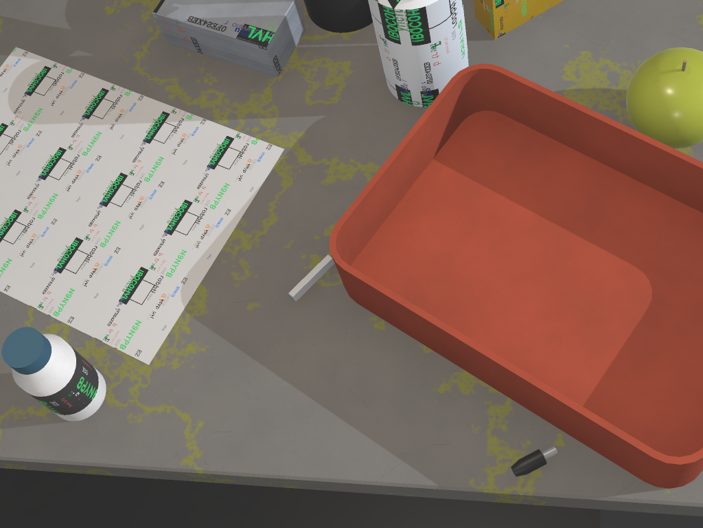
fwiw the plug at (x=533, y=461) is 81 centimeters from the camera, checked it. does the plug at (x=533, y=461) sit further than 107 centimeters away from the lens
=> No
